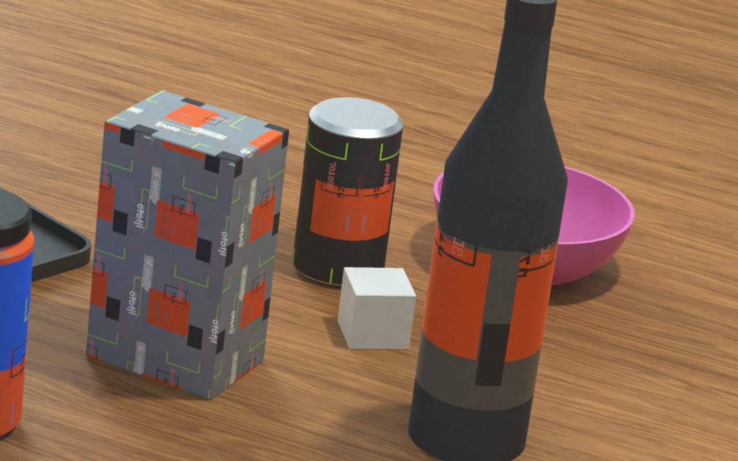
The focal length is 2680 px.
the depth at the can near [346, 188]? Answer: Roughly 1.9 meters.
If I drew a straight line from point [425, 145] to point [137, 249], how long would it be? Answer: Just about 0.5 meters.
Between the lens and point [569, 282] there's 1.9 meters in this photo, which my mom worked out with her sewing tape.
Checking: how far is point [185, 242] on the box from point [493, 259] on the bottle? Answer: It comes to 0.2 meters.
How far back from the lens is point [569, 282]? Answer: The camera is 1.9 meters from point [569, 282].
